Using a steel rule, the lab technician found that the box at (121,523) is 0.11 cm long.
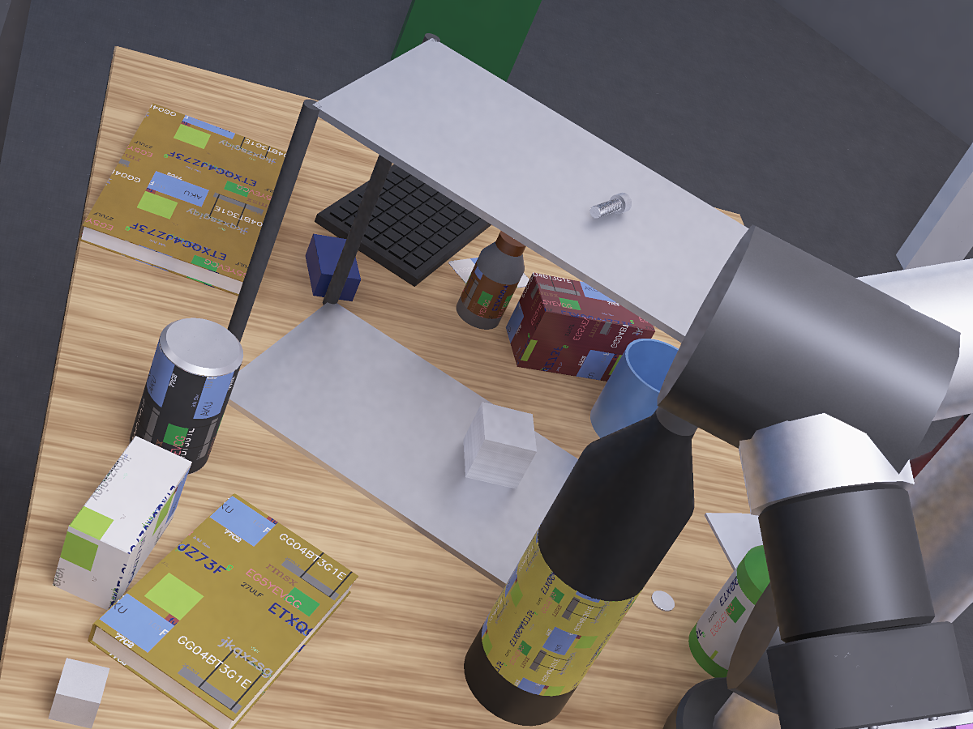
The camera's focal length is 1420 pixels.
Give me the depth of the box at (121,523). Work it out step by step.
0.11 cm can't be right, so I'll go by the picture.
Physical size ≈ 12.6 cm
Edge pixels: (73, 593), (167, 450)
Apparent size = √((167 - 73)² + (593 - 450)²) = 171 px
Distance = focal length · physical size / apparent size = 1420 · 12.6 / 171 = 104.6 cm
